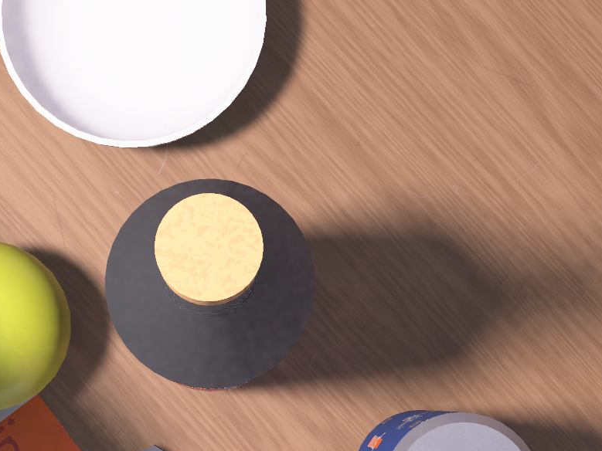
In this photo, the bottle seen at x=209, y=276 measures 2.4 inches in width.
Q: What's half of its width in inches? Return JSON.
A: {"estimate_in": 1.2}
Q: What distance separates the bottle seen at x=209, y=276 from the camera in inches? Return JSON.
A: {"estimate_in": 12.1}
